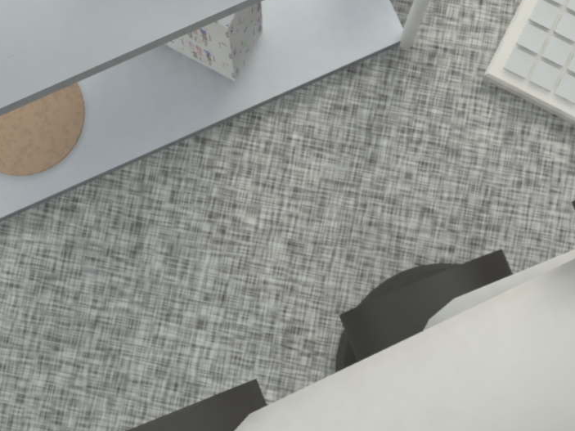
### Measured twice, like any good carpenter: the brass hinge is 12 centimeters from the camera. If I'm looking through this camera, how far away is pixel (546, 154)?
102.5 centimeters

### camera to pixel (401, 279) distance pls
98.1 centimeters

